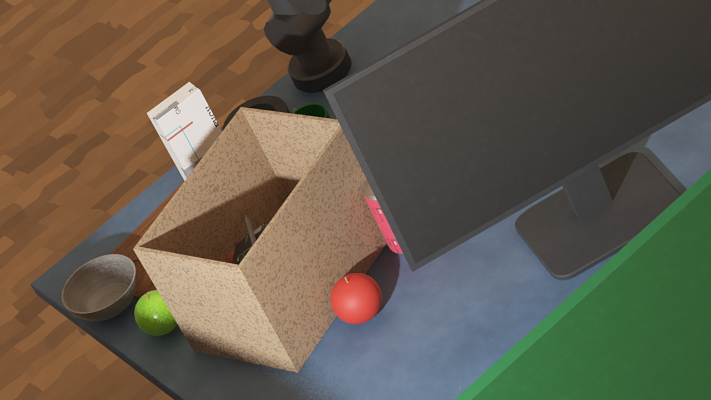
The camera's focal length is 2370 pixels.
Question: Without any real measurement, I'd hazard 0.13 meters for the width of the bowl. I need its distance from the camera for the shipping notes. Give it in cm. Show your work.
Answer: Physical size ≈ 12.2 cm
Edge pixels: (65, 307), (136, 271)
Size in the image = √((136 − 65)² + (307 − 271)²) = 80 px
Distance from the camera = focal length × physical size / size in the image = 2370 × 12.2 / 80 = 361.4 cm
